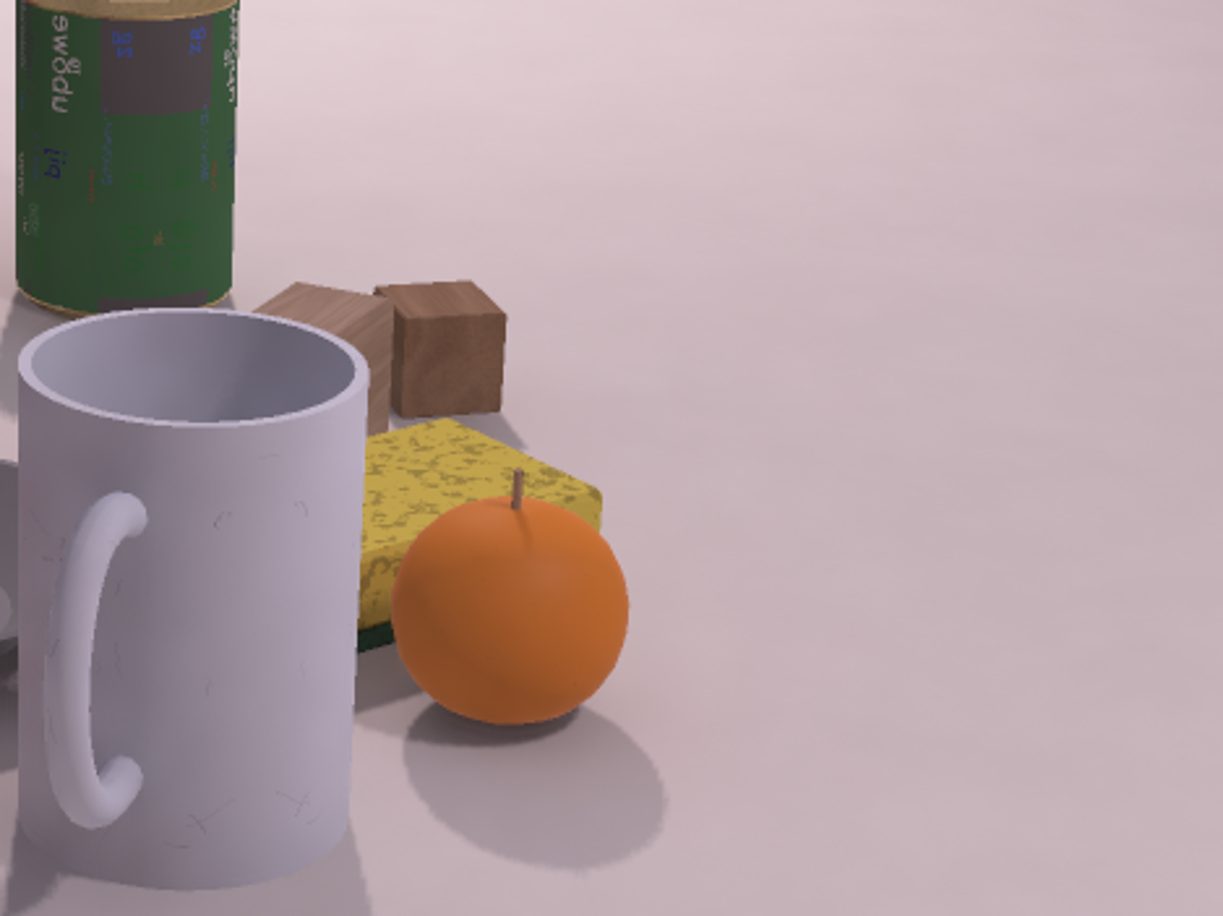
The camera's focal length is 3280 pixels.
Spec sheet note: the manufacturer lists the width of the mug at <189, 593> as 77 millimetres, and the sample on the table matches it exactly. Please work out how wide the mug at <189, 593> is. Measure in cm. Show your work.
True span = 7.7 cm, as given
There's nothing to calculate: the width is 7.7 cm.
